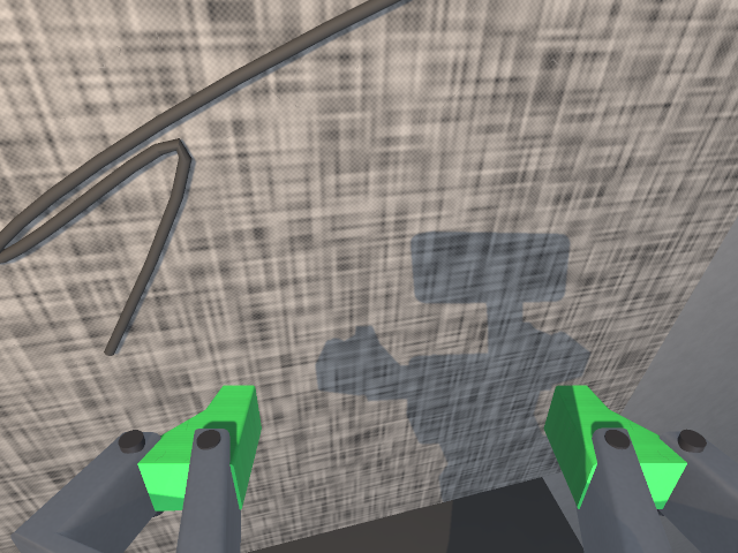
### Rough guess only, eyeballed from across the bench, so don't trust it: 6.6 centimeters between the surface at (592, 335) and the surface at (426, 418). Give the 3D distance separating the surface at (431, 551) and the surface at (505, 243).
It's about 44.2 centimeters.

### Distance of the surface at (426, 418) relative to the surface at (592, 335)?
That's roughly 14.2 centimeters.

